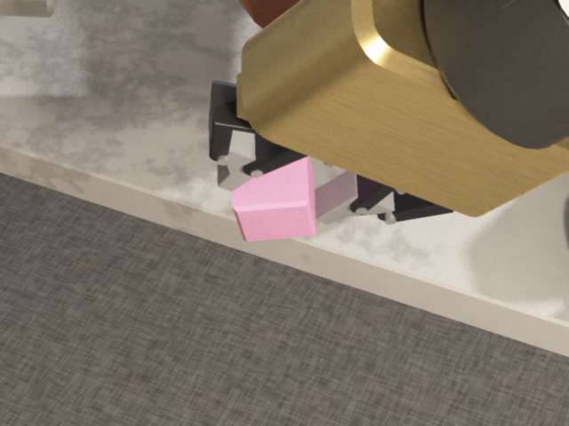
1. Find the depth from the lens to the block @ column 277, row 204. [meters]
0.497
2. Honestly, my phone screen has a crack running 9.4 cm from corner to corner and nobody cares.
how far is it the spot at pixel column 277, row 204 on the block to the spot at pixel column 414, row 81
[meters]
0.102
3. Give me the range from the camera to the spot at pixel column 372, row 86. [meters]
0.414
